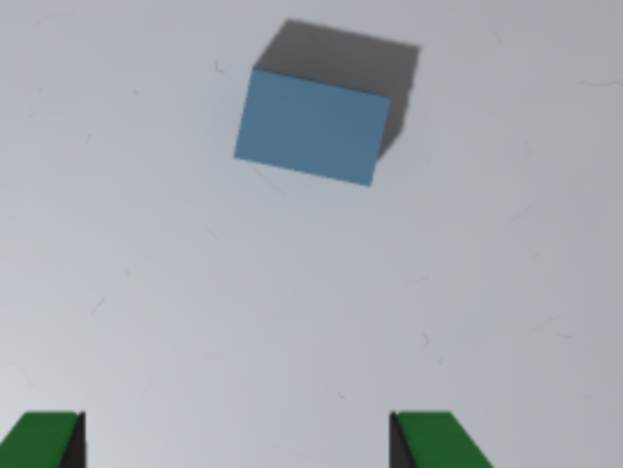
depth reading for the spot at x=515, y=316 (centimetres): 40.1
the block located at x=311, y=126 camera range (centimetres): 36.2
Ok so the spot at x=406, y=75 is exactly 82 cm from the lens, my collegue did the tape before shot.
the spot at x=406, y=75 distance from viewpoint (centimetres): 82
